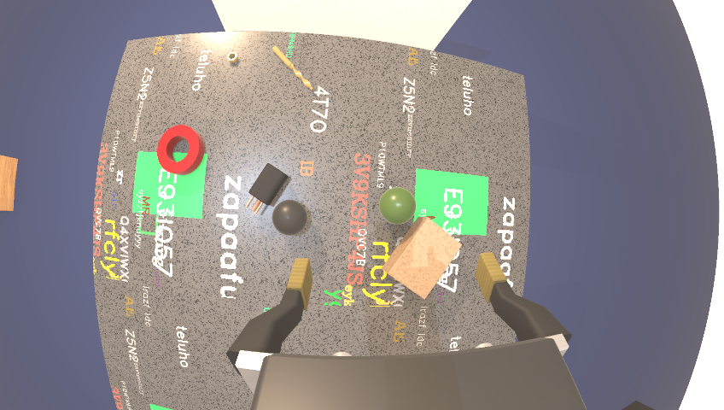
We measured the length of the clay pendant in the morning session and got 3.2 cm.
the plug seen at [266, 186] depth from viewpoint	31.6 cm.
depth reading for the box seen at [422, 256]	33.2 cm.
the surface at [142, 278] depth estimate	31.2 cm.
